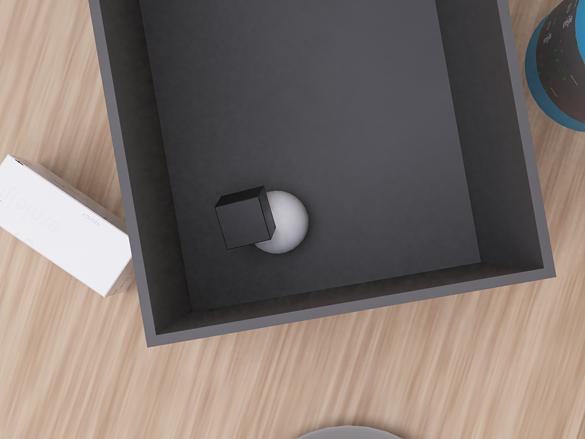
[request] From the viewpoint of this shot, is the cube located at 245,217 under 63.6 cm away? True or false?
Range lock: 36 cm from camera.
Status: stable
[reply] True
